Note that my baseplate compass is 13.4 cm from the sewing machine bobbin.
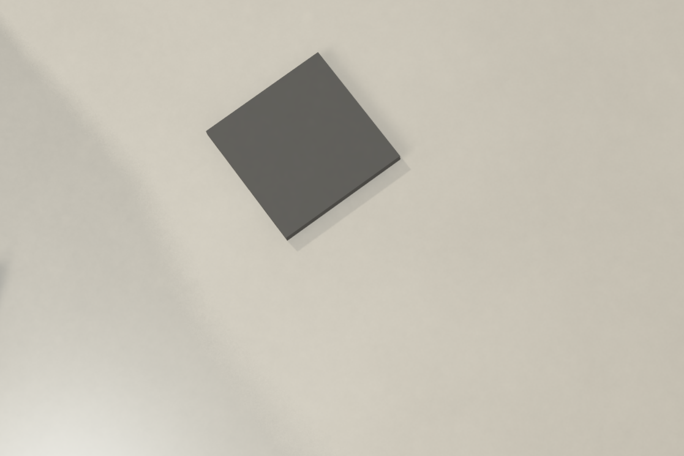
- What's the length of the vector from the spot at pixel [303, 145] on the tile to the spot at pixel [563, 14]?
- 10 cm.
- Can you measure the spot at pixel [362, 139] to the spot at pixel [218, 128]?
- 4.9 cm.
